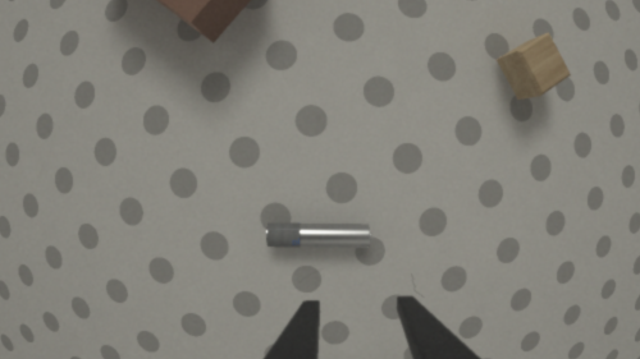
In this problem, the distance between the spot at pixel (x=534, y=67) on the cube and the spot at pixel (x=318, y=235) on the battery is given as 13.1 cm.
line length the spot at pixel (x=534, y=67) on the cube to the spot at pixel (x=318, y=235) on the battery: 13.1 cm.
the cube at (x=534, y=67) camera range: 14.3 cm.
